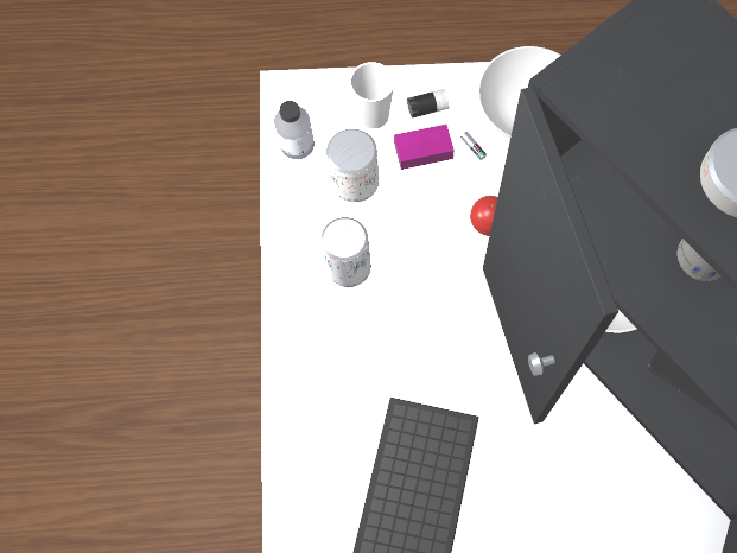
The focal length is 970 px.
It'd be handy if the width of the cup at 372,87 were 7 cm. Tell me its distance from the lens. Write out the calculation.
Physical size ≈ 6.1 cm
Edge pixels: (353, 95), (392, 95)
Size in the image = 392 - 353 = 39 px
Depth = focal length * physical size / size in the image = 970 * 6.1 / 39 = 151.7 cm
